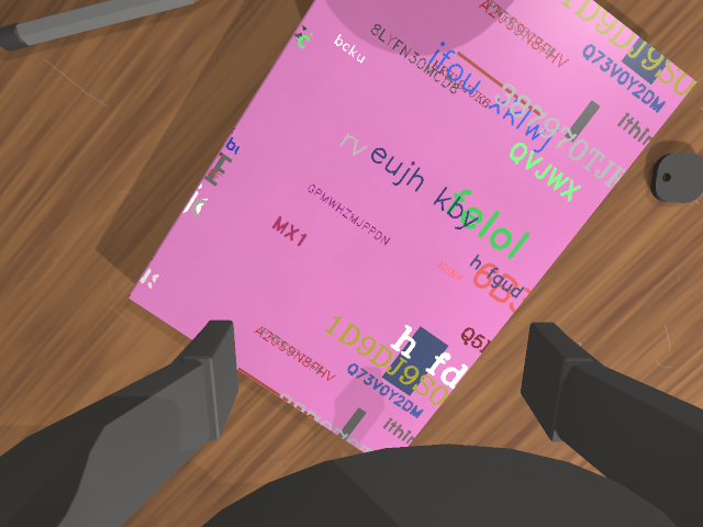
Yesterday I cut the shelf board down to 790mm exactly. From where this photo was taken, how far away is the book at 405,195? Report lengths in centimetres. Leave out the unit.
19.3
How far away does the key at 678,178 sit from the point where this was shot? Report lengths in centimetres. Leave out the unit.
20
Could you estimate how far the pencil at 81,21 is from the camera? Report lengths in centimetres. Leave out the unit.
19
